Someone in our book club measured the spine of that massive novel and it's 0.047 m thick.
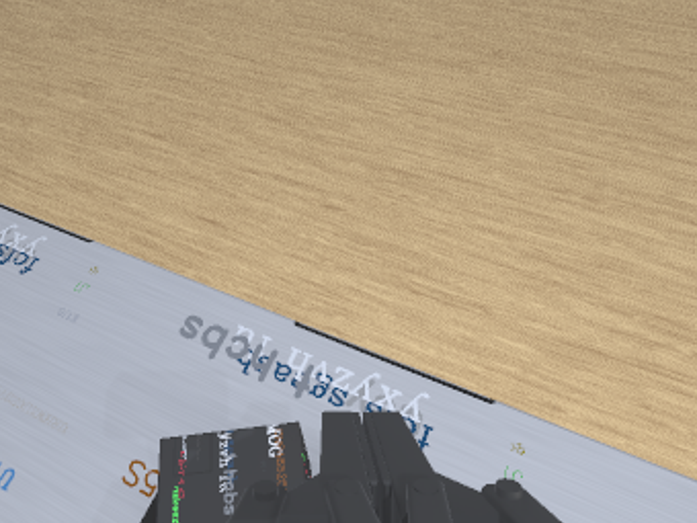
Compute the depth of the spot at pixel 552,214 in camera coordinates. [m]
1.388

